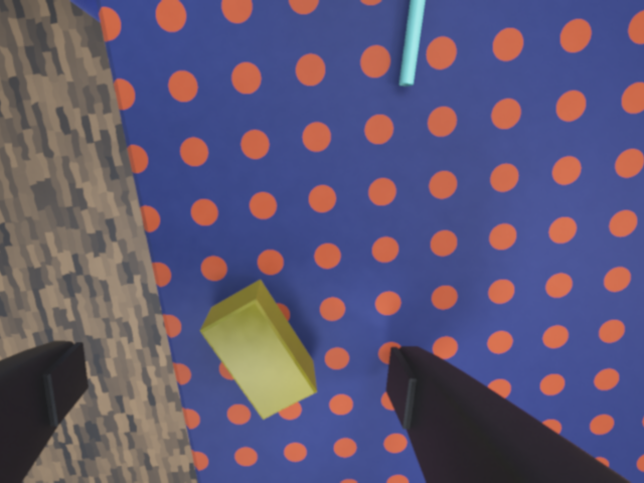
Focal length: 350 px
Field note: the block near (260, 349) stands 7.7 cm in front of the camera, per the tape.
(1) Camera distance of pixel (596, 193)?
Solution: approx. 9.1 cm
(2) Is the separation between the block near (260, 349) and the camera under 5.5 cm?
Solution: no
